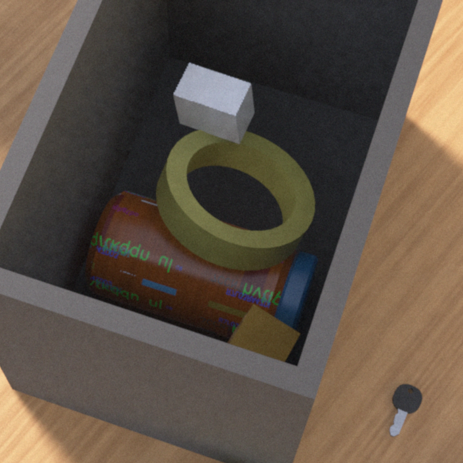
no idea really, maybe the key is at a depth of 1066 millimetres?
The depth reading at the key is 818 millimetres.
